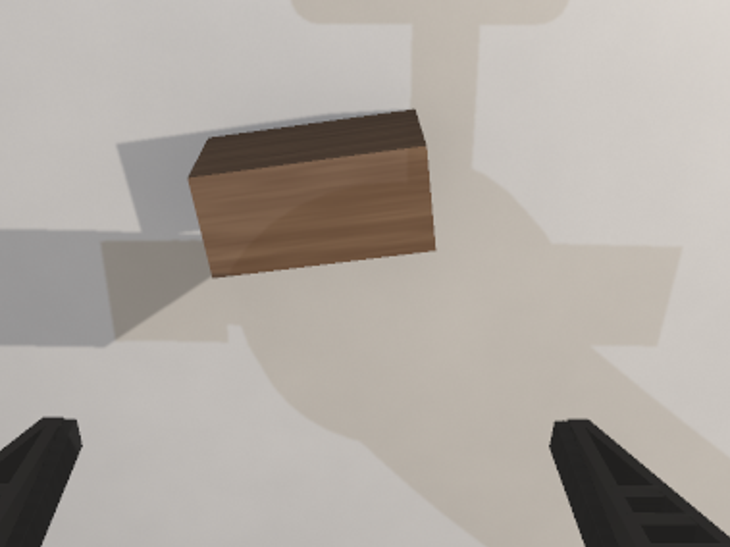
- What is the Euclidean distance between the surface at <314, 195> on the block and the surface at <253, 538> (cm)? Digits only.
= 14.7
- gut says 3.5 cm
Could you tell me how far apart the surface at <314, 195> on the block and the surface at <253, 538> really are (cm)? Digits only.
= 14.7
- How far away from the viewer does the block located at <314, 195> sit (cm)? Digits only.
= 17.3
